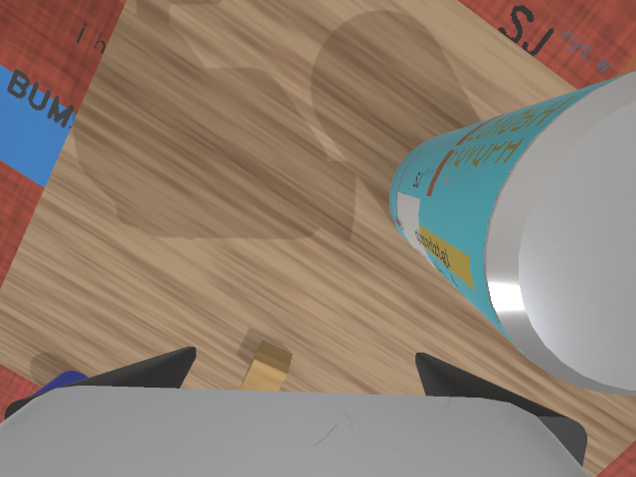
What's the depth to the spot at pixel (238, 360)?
About 0.2 m
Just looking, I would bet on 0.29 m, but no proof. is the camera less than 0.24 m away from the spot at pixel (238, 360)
Yes
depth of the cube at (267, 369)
About 0.18 m
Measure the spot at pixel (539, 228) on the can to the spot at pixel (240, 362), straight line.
About 0.19 m
